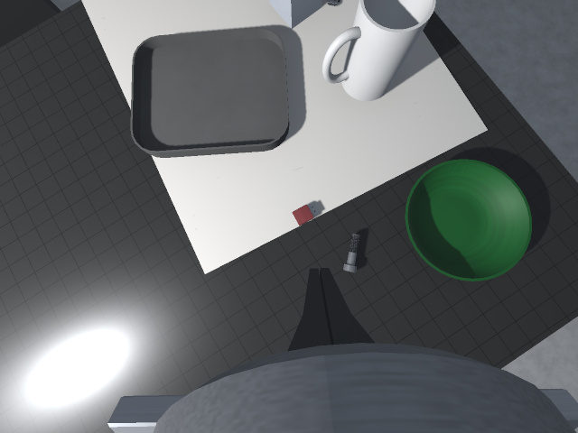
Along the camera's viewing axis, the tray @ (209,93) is 13.6 inches out.
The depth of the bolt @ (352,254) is 11.9 inches.
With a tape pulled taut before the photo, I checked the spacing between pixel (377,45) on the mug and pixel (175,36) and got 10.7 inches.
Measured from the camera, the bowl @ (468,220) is 12.2 inches away.
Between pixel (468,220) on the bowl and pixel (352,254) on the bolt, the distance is 6 inches.
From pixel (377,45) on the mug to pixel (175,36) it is 10.7 inches.
